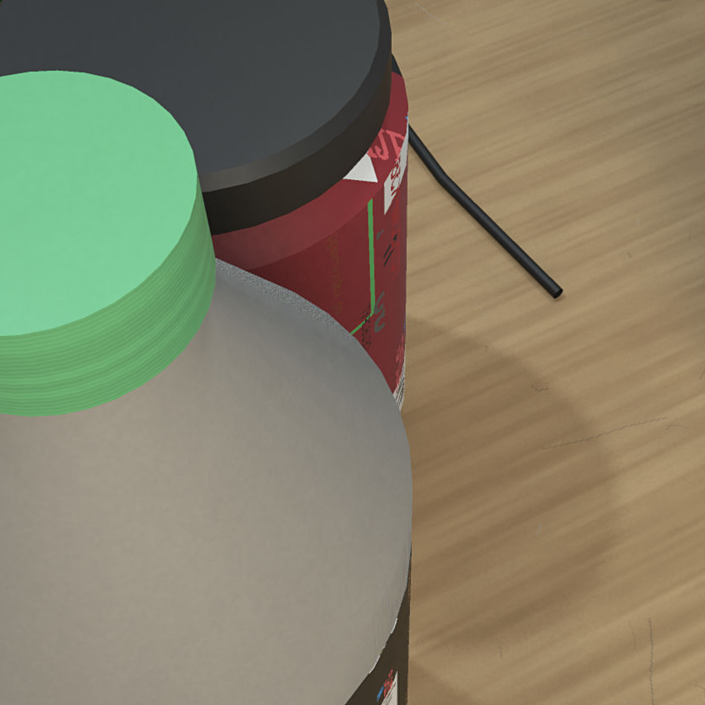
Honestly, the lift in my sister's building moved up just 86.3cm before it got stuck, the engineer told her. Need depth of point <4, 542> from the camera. 11.8cm
